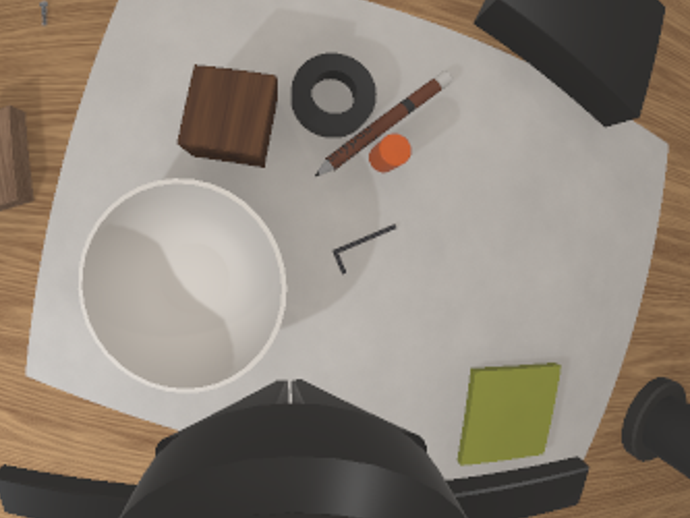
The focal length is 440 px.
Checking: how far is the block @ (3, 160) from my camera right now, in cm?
25 centimeters.
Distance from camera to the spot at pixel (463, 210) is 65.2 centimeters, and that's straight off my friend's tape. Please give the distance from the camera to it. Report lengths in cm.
65.2 centimeters.
